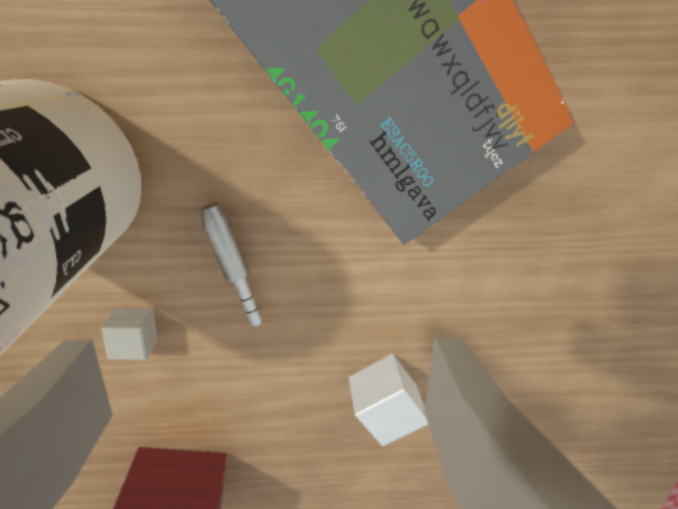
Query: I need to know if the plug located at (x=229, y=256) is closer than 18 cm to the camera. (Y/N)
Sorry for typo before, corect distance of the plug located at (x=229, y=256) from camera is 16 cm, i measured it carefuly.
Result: Y.
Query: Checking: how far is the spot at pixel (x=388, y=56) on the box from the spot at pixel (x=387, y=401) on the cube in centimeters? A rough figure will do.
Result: ~13 cm.
